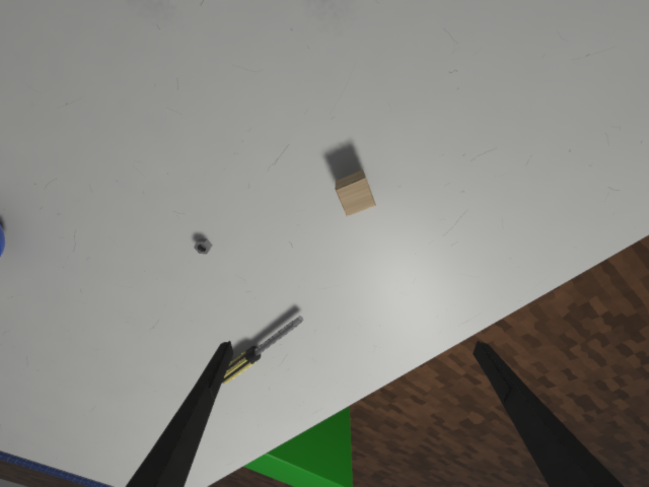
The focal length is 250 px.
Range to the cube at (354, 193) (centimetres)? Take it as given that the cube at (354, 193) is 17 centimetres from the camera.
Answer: 17 centimetres
